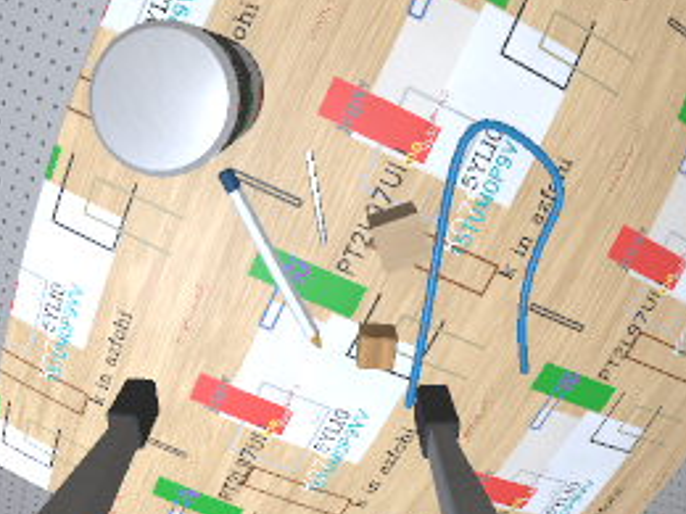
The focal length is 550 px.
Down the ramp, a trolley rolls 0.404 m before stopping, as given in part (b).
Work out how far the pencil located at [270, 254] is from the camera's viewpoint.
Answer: 0.362 m.
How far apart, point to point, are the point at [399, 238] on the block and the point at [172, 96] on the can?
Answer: 0.165 m.
